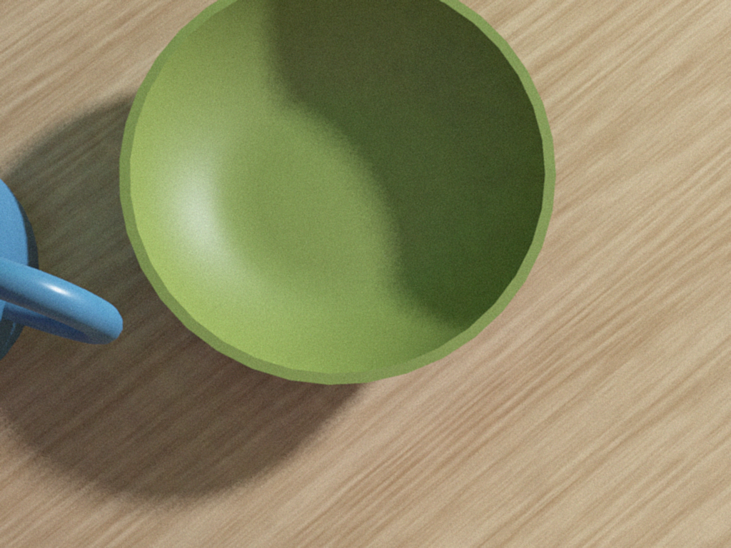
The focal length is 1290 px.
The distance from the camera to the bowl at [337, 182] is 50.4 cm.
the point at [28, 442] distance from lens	48.8 cm.
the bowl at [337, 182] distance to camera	50.4 cm.
